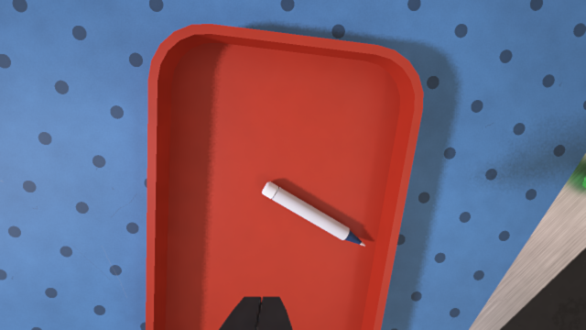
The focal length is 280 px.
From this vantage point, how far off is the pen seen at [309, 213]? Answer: It's 19.7 cm away.
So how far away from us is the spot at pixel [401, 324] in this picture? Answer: 23.4 cm from the camera.
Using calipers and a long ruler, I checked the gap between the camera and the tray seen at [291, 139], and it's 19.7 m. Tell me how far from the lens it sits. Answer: That 19.7 m doesn't fit this picture. I'd estimate 19.7 cm.
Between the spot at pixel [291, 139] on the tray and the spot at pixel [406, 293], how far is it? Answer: Close to 15.9 cm.
